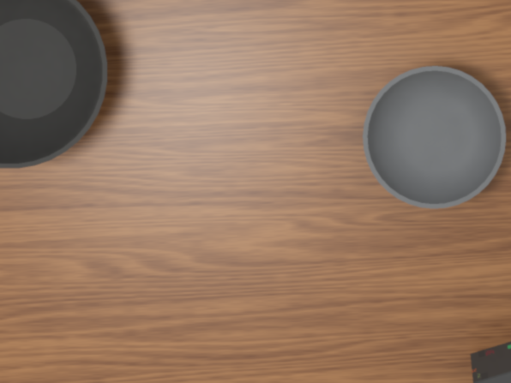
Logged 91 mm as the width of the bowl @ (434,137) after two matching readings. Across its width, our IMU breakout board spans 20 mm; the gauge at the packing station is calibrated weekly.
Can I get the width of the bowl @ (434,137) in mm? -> 91
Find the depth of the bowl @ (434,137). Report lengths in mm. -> 910
